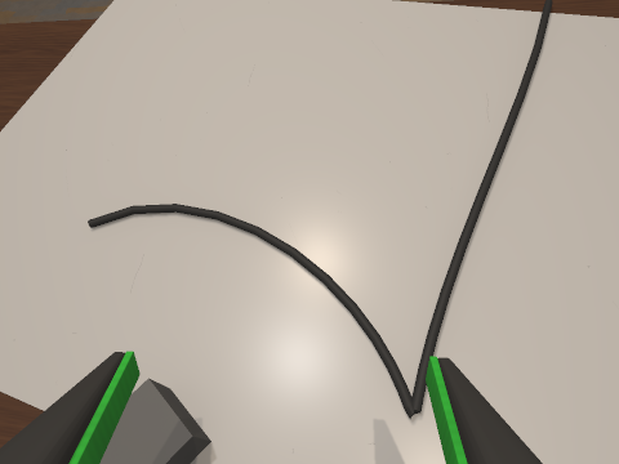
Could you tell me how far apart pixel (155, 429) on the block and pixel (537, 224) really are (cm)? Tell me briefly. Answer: Estimated: 23.7 cm.
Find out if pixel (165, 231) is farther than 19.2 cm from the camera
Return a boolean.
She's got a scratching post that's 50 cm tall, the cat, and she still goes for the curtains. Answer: true
